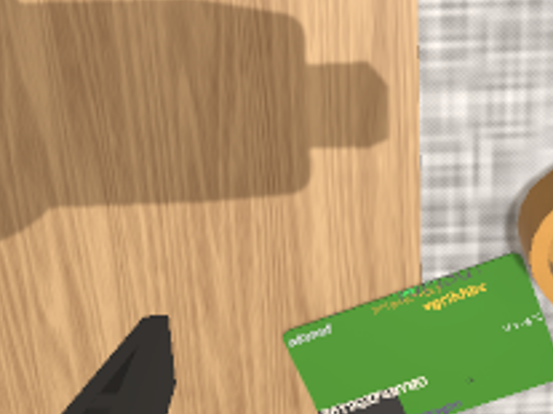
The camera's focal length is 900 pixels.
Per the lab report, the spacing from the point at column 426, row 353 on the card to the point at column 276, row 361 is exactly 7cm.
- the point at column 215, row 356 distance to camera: 43.4cm.
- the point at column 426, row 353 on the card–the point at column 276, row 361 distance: 7cm.
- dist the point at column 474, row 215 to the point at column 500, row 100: 5.5cm.
